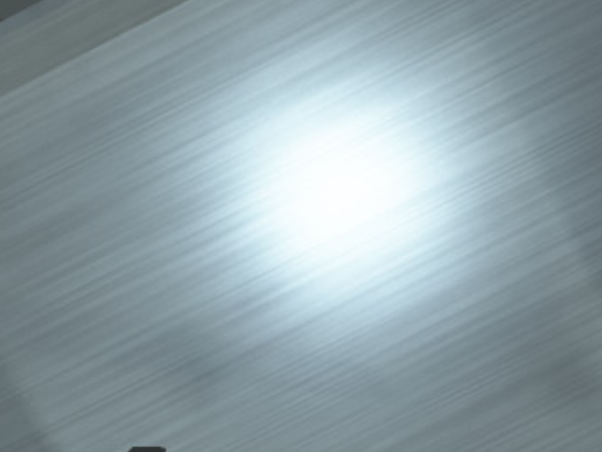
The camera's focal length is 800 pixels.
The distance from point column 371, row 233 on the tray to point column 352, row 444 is 0.05 meters.
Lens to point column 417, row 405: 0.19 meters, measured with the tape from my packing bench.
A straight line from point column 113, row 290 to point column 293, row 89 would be 0.06 meters long.
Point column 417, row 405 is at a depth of 0.19 meters.
